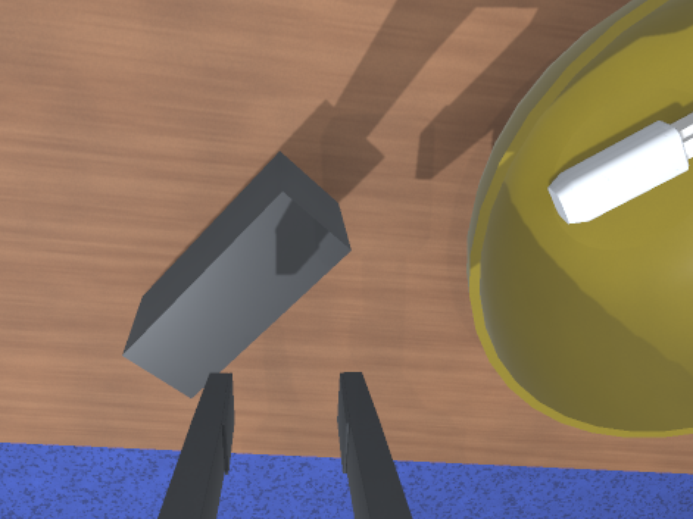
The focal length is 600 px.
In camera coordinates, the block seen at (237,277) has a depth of 7.3 inches.
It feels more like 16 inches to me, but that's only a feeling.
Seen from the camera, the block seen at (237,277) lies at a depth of 7.3 inches.
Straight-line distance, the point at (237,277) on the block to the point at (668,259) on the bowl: 6.6 inches.
